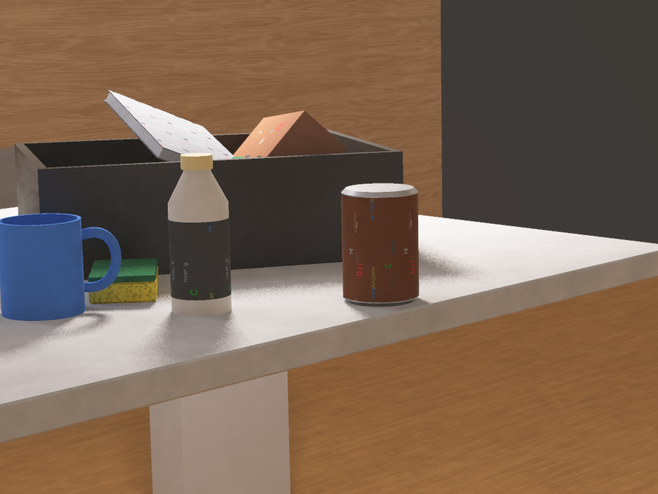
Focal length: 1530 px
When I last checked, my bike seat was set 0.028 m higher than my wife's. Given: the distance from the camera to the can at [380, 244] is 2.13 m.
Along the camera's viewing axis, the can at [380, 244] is 2.13 m out.
